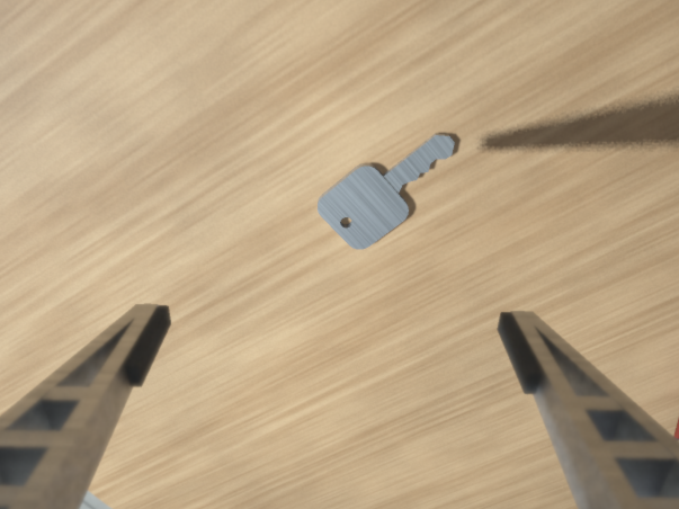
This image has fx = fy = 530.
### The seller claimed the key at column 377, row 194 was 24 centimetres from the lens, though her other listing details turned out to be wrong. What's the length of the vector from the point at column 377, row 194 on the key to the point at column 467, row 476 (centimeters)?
approximately 15 centimetres

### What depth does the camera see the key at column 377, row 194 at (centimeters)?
approximately 17.4 centimetres

